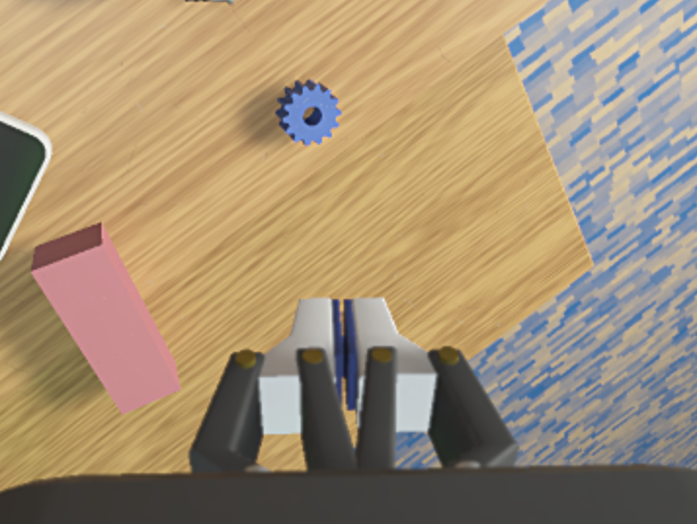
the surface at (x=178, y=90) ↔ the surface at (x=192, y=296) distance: 116 mm
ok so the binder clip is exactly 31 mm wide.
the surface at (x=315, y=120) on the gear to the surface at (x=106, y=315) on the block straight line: 144 mm
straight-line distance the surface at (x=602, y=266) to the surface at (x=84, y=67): 1870 mm
